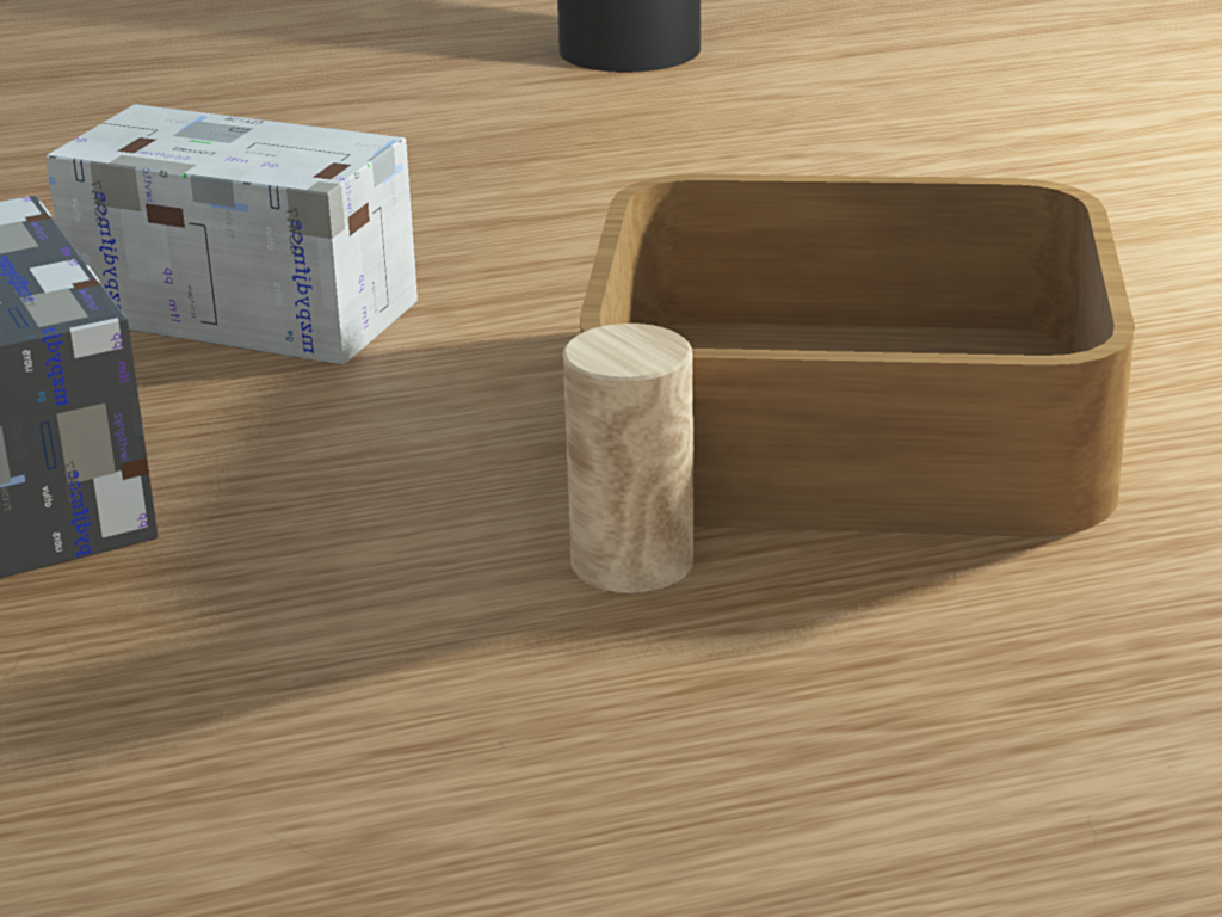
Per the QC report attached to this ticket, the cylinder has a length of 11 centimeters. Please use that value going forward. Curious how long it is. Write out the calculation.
Actual size ≈ 11.0 cm, as given
There's nothing to calculate: the length is 11.0 cm.
